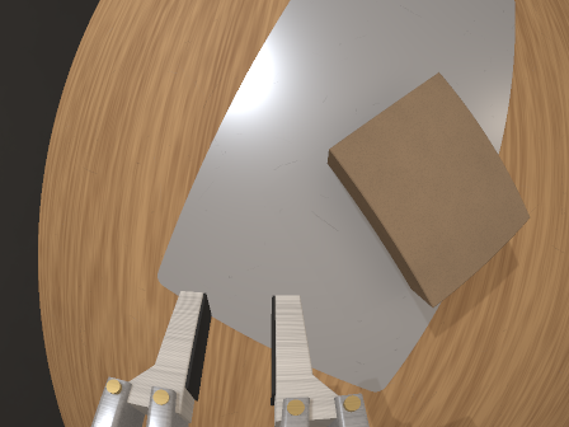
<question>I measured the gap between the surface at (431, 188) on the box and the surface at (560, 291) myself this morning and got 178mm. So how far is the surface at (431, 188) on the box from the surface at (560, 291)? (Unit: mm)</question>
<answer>178mm.</answer>
